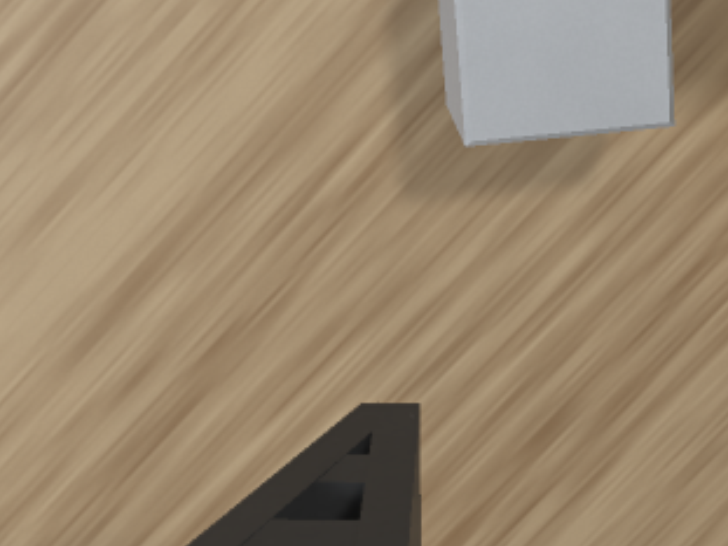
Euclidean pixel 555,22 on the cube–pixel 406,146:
52mm.
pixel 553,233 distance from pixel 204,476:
86mm.
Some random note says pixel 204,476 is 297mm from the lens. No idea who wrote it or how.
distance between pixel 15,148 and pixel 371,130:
67mm.
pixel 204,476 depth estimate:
278mm.
